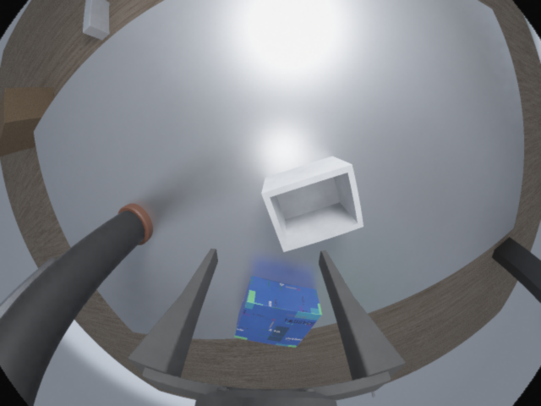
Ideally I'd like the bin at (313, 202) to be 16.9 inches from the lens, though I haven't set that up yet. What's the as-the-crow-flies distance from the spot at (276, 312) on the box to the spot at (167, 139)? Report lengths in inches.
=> 14.3 inches
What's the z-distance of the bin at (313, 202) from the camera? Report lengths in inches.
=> 12.6 inches
